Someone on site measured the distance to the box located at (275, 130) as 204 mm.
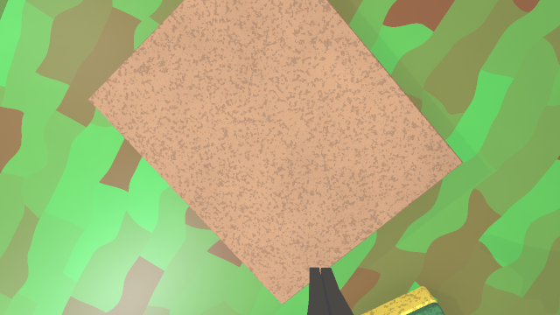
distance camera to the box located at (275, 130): 204 mm.
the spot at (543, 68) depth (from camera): 249 mm.
